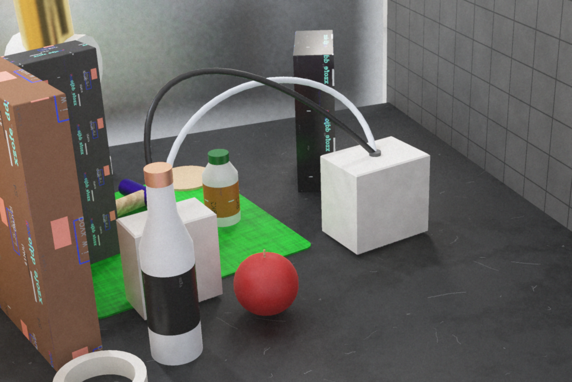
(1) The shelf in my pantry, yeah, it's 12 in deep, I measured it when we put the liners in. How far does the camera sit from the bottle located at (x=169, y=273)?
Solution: 39 in.
